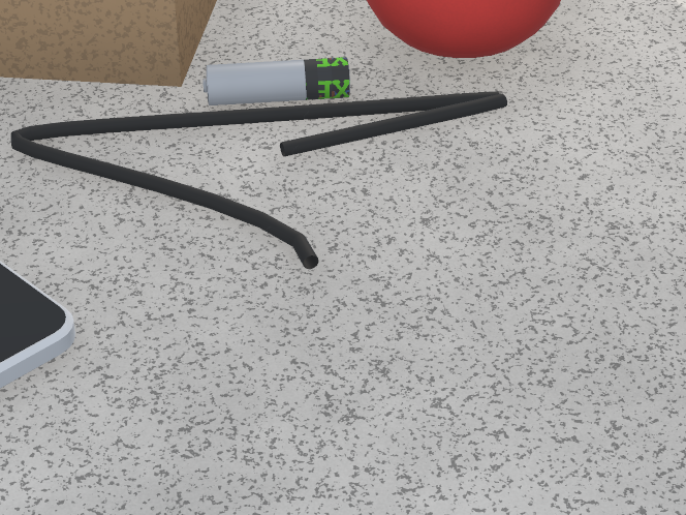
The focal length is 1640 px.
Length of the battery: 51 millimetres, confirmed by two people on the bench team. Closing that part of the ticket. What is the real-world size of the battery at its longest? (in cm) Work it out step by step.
Physical span ≈ 5.1 cm, as given
So the length is 5.1 cm.
